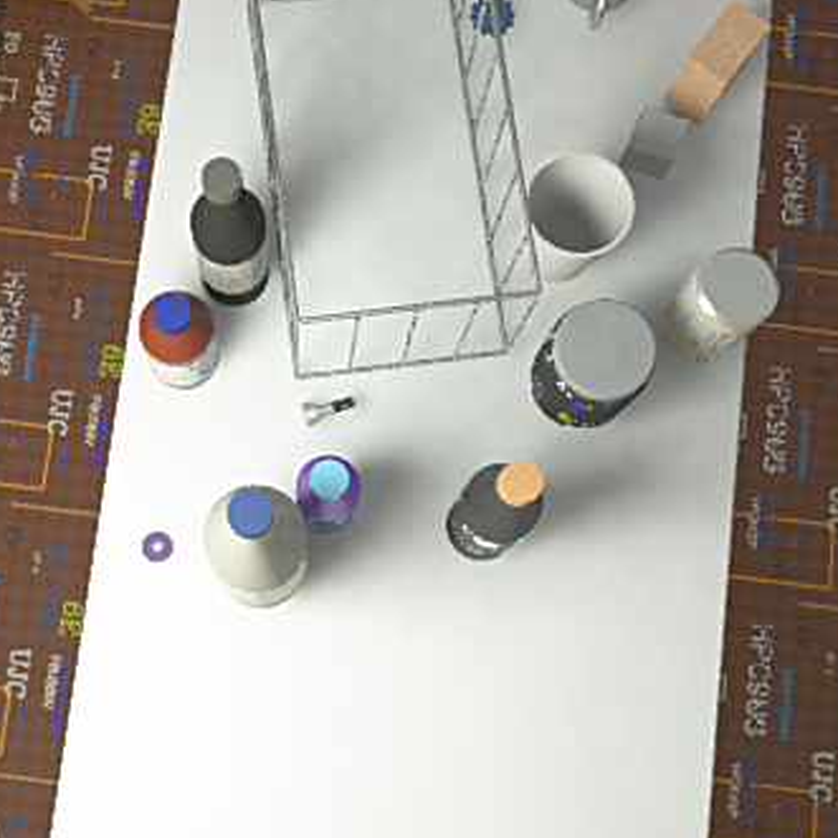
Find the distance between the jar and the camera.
115.3 cm.

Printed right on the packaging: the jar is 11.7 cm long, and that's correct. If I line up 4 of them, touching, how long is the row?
46.8 cm.

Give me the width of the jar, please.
8.3 cm.

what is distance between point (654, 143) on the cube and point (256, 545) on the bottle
54.3 cm.

